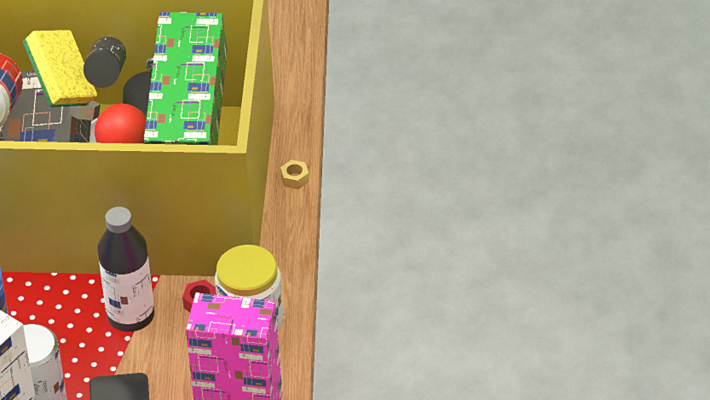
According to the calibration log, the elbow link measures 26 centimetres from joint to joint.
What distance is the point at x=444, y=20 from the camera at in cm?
approx. 501 centimetres

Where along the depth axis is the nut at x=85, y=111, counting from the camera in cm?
approx. 380 centimetres

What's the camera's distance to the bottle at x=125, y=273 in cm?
approx. 367 centimetres

